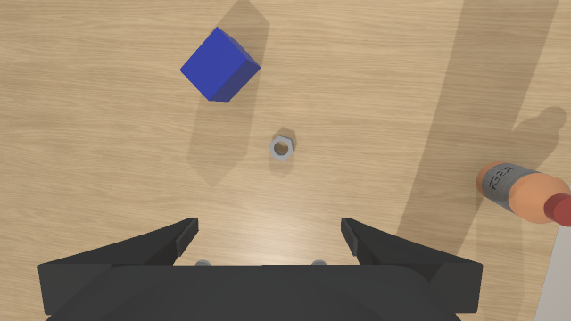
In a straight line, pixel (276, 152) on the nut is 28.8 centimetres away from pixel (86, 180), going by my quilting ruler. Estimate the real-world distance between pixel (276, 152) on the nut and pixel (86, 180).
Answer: 28.8 centimetres
